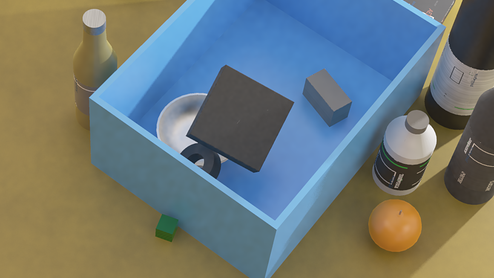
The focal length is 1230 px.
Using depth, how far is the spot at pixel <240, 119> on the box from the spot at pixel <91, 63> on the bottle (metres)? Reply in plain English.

My estimate is 0.21 meters.

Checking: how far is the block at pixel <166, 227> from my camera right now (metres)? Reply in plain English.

Depth: 1.65 meters.

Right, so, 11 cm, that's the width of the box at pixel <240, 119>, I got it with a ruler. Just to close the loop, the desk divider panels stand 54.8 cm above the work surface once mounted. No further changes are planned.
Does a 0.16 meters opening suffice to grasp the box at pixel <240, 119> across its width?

Yes

